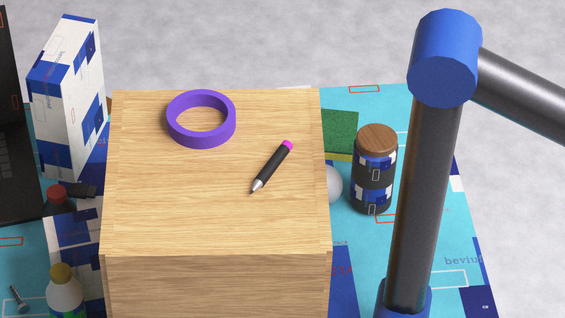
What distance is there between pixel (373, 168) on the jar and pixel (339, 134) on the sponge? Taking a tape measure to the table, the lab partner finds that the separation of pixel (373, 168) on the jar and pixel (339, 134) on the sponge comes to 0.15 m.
0.15 m
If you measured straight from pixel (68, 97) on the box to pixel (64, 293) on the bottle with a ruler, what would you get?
0.27 m
